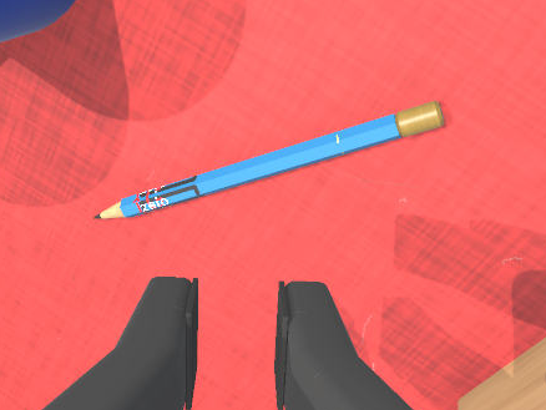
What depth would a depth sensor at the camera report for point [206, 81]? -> about 8.4 inches
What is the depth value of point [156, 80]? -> about 8.6 inches
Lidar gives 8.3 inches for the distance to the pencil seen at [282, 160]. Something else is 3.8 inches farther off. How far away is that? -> 12.1 inches
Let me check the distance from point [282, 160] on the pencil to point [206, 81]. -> about 1.5 inches
